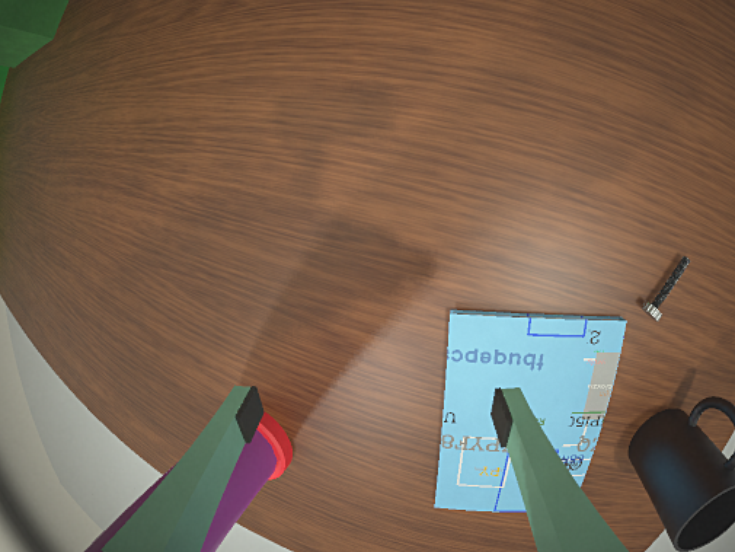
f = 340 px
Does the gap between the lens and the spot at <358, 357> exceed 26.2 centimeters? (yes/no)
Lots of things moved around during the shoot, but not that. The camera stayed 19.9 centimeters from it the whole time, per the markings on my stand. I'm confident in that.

No.

